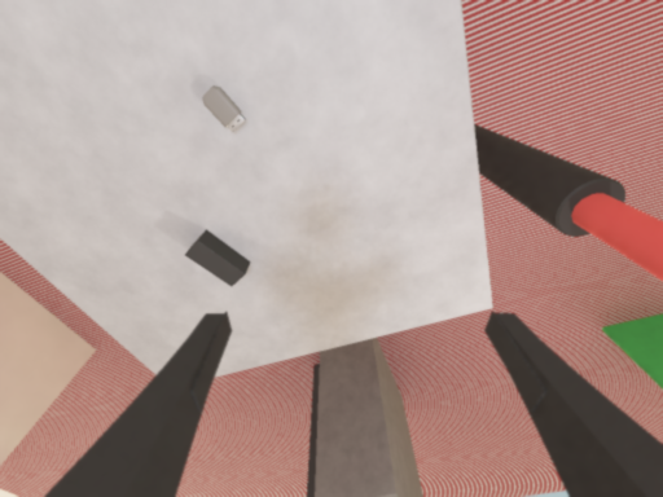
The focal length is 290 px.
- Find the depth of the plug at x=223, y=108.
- Approx. 34.2 centimeters.
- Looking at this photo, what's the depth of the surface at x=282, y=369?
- Approx. 205.8 centimeters.
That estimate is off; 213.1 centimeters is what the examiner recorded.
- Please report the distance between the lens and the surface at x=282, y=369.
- 213.1 centimeters.
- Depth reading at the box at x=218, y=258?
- Approx. 44.4 centimeters.
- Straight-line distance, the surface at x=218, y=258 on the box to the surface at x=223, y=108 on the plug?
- Approx. 21.2 centimeters.
